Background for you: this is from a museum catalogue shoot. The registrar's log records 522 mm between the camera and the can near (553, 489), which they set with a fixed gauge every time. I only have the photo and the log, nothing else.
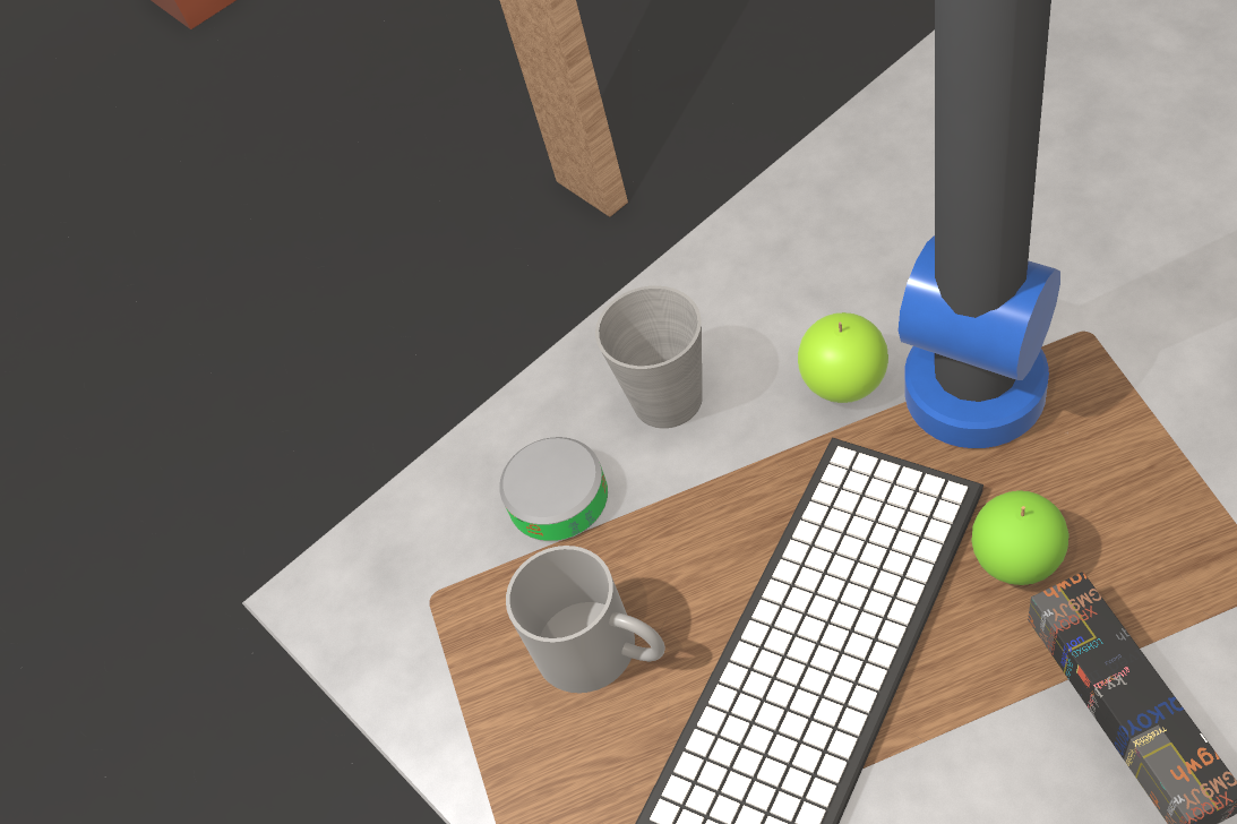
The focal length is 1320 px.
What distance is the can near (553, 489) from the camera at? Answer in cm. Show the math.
Depth = 52.2 cm (your figure)
No estimate is needed, so the answer is 52.2 cm.
